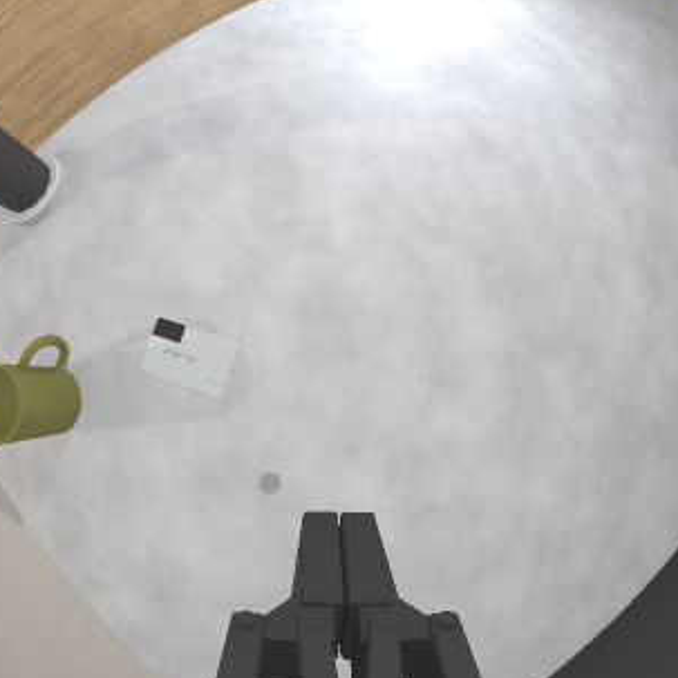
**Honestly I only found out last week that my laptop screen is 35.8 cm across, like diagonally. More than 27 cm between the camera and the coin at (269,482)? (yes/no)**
yes

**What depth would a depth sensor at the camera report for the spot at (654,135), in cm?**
45.2

